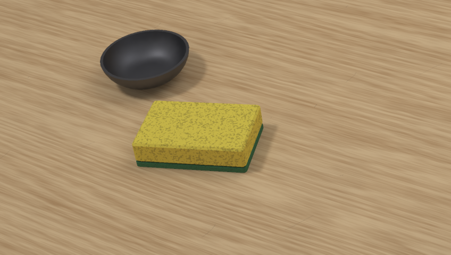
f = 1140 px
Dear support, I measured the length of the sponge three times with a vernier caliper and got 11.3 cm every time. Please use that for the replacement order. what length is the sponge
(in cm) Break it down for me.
True size = 11.3 cm (your figure)
So the length is 11.3 cm.
